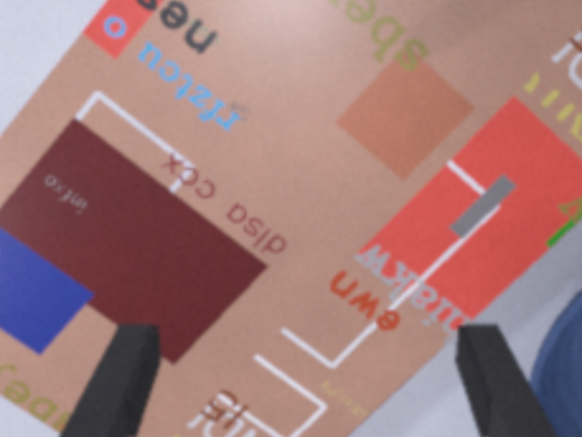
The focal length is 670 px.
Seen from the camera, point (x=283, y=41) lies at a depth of 20 centimeters.
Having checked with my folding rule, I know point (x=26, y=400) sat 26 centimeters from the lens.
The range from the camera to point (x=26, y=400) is 26 centimeters.
